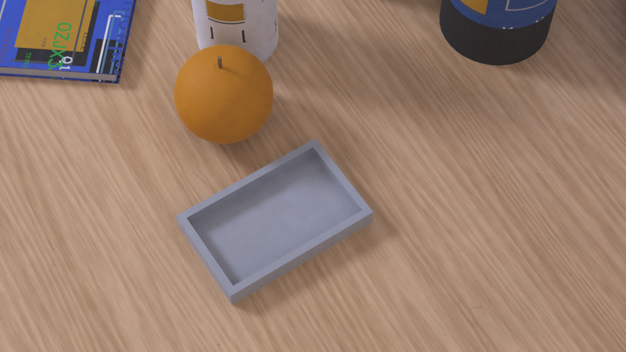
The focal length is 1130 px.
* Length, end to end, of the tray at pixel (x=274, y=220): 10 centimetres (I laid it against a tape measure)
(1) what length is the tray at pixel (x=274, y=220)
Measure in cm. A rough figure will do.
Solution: 10
